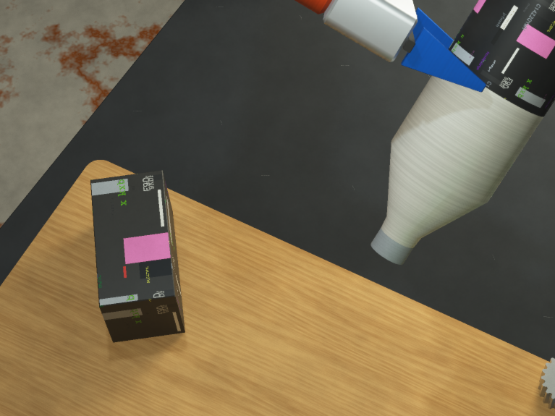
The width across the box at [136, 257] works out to 2.9in.
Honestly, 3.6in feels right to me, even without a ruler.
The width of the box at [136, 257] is 2.9in.
